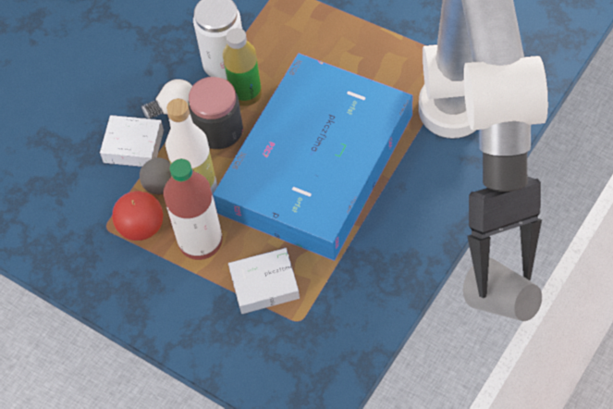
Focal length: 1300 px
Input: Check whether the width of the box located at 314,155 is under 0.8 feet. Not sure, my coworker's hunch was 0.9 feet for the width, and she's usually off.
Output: Yes
